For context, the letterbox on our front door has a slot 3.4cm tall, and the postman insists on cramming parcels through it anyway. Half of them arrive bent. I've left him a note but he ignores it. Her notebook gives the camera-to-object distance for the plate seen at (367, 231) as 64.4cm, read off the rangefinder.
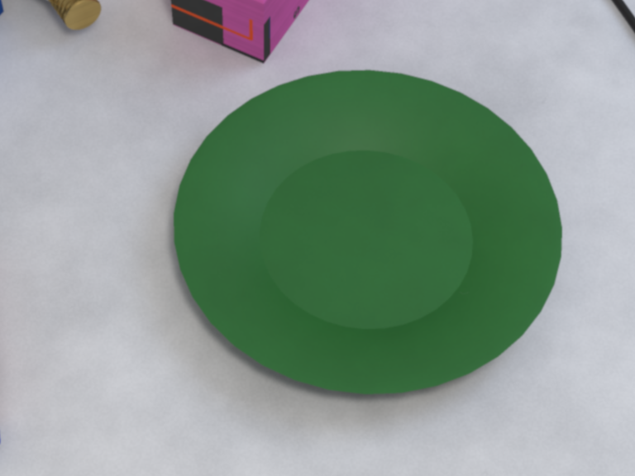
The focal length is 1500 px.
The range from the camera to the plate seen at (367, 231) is 64.4cm.
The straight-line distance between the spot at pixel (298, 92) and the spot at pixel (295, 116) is 1.2cm.
